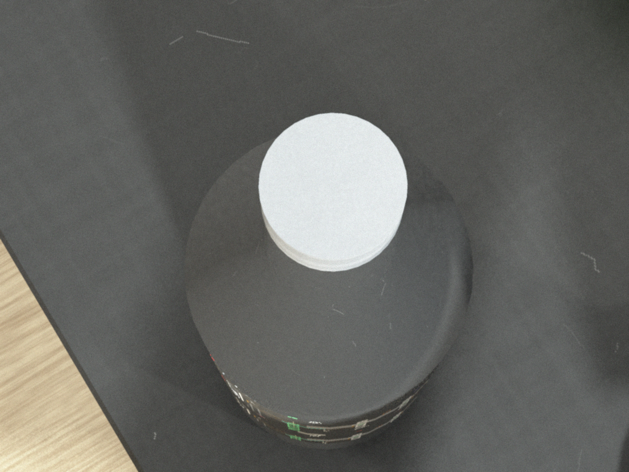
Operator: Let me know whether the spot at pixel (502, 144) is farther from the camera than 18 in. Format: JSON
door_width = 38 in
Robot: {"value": true}
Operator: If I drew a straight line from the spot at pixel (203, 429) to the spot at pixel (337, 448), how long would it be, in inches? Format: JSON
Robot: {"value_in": 2}
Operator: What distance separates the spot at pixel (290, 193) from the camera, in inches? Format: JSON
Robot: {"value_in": 15}
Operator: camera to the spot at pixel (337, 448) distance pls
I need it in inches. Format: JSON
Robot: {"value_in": 26}
